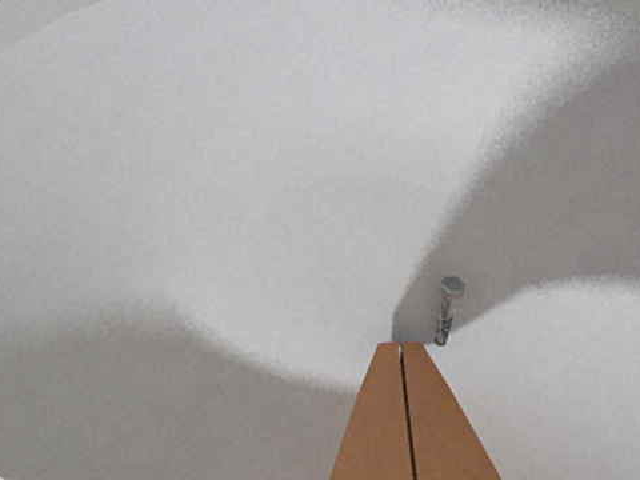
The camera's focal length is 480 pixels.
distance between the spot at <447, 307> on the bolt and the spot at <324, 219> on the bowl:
3.3 centimetres
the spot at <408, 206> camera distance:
8.7 centimetres
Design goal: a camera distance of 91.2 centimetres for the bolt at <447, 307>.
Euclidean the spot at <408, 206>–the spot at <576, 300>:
4.2 centimetres
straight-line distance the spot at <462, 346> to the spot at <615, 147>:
6.3 centimetres
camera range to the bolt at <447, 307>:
9.9 centimetres
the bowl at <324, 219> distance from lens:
9 centimetres
